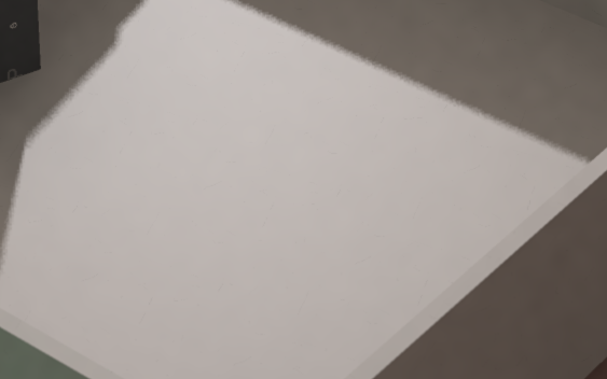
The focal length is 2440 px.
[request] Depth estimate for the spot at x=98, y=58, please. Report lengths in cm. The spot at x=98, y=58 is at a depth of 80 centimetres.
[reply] 80
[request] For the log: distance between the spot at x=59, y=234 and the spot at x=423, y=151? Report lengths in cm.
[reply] 11.9
